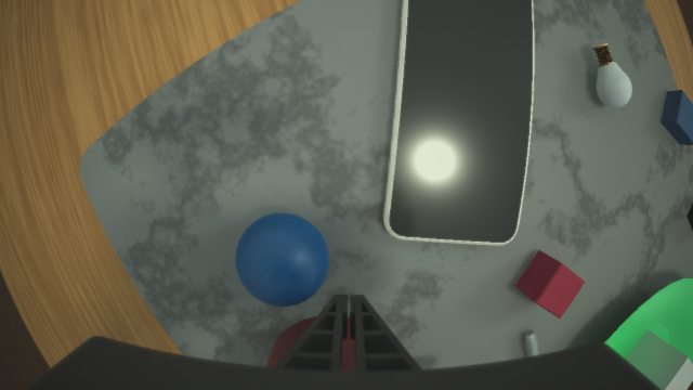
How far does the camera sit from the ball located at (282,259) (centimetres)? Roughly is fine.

13 cm

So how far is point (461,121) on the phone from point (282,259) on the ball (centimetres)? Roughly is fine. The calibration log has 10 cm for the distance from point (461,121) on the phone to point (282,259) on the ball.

10 cm

